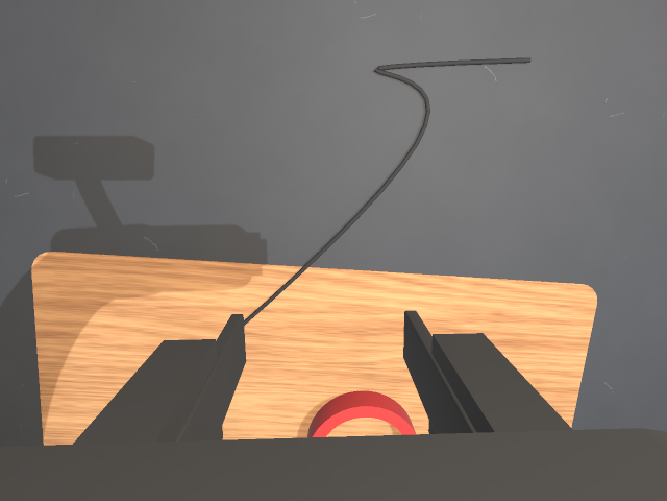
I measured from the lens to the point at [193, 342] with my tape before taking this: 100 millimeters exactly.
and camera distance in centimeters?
10 centimeters.
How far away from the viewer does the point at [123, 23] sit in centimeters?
25.7 centimeters.
